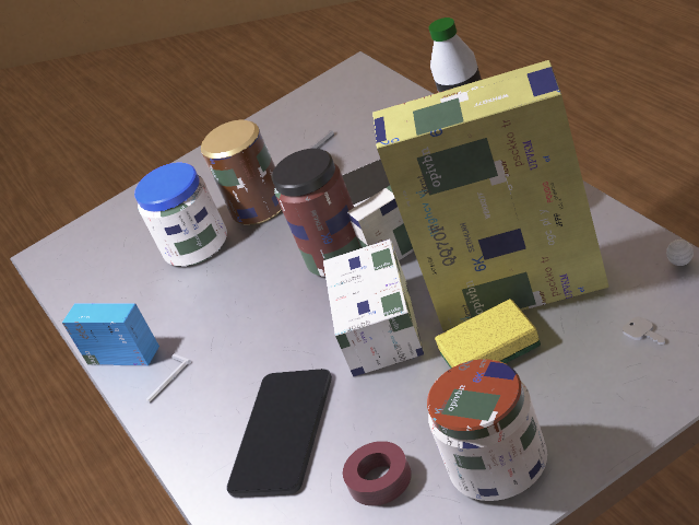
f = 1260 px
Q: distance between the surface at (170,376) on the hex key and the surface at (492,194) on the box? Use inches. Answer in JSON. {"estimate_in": 16.3}
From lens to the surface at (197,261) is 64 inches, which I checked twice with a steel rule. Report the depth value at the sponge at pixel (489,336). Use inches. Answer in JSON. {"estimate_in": 52}
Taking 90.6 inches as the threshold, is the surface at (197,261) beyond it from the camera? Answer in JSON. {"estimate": false}
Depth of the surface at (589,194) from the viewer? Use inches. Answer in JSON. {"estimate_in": 58.8}
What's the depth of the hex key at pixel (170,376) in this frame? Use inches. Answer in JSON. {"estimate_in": 57.7}
